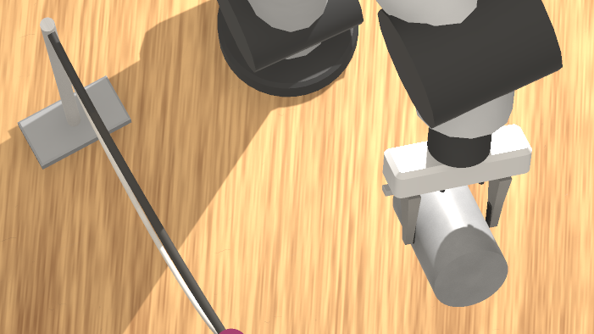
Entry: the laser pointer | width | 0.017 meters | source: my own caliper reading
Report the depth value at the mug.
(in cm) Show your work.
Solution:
Actual span: about 6.4 cm
Opposite edges: (420, 263), (489, 228)
Apparent span = sqrt((489 - 420)^2 + (263 - 228)^2) = 77 px
Focal length: about 3370 px
Depth = focal length * actual span / apparent span = 3370 * 6.4 / 77 = 280.1 cm
